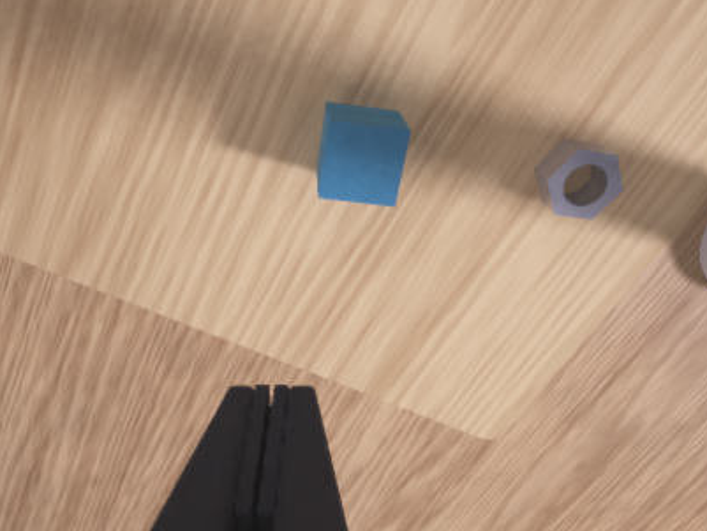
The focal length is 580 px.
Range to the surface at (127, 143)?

31.6 cm.

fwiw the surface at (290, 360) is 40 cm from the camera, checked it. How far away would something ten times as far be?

400 cm.

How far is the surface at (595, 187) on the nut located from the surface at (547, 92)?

6.3 cm.

